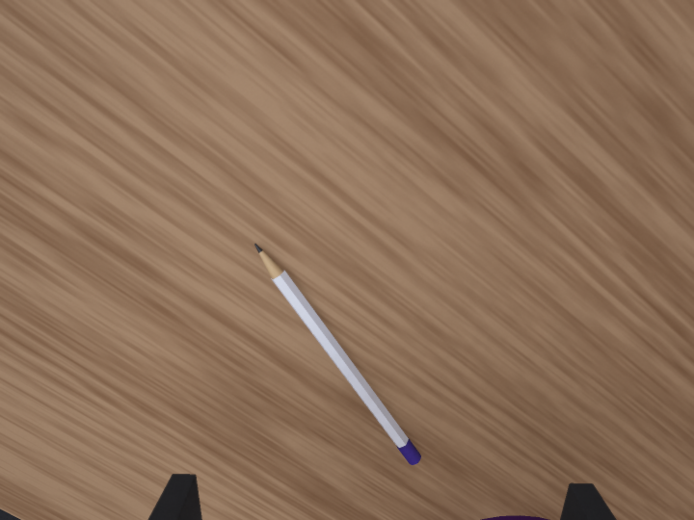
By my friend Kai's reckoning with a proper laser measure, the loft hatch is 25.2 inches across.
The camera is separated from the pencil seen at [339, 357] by 8.1 inches.
